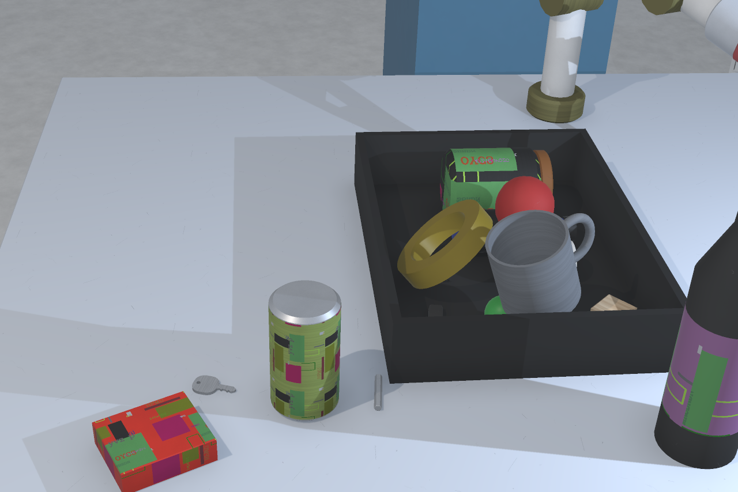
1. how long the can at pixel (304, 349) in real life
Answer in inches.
5.2
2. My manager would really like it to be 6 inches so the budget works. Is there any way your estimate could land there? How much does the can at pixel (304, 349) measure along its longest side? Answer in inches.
5.2
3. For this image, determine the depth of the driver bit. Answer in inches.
40.2
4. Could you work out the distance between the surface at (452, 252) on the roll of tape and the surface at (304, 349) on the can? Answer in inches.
9.2
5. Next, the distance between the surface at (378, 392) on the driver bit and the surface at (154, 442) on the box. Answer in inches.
8.7
